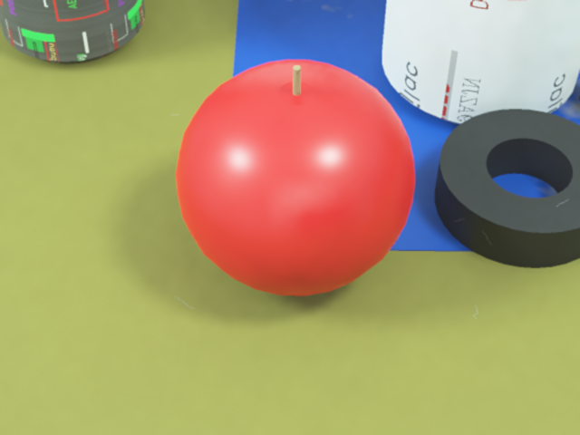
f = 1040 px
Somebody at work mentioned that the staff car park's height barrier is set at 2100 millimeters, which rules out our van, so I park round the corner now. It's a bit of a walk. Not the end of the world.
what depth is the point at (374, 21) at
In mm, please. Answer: Around 480 millimeters
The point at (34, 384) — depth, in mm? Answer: Around 342 millimeters
